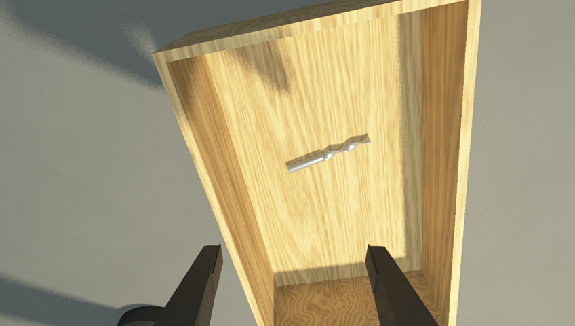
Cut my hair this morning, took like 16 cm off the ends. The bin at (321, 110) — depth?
The bin at (321, 110) sits 22.3 cm from the camera.
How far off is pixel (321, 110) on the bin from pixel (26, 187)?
The Euclidean distance from pixel (321, 110) on the bin to pixel (26, 187) measures 24.3 cm.
